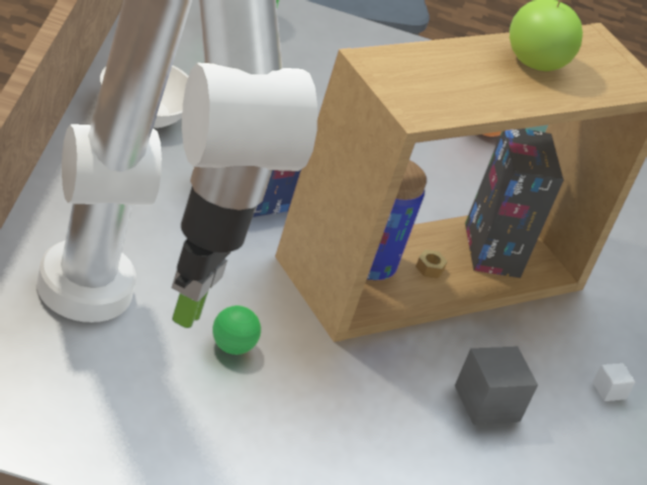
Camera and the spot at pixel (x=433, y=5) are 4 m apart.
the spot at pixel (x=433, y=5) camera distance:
4 m
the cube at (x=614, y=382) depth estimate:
1.91 m
